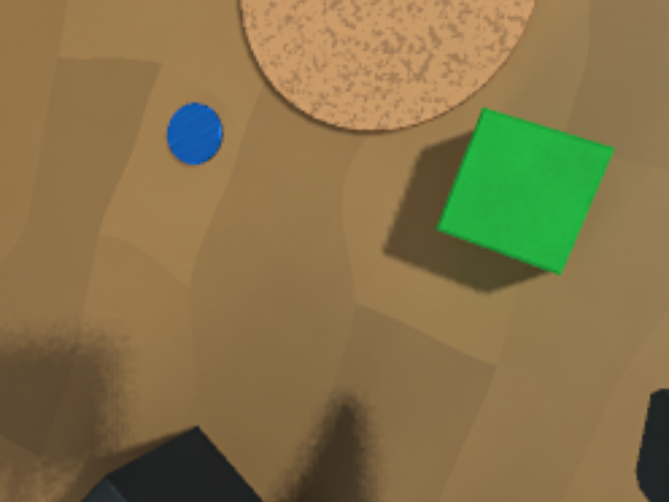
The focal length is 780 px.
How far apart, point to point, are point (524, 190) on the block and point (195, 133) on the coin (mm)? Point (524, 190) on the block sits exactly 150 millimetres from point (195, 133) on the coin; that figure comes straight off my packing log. 150
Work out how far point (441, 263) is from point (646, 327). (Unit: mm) 78
